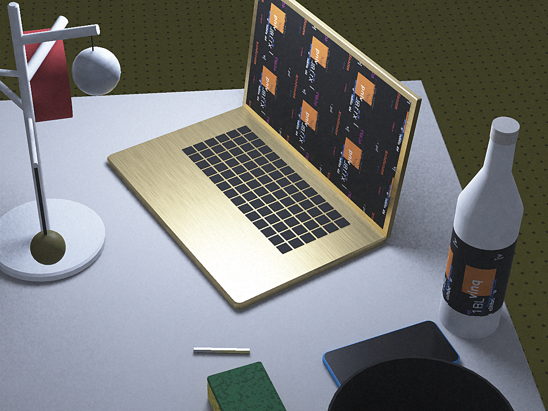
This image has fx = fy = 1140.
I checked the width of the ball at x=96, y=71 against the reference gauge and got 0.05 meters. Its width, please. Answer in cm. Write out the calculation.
Actual size ≈ 5.0 cm (from the question)
Answer: 5.0 cm
